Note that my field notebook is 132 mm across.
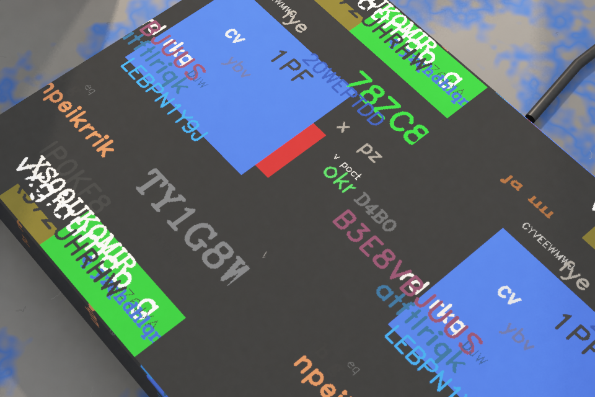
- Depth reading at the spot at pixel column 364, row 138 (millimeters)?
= 382
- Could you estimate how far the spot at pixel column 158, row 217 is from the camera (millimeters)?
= 363
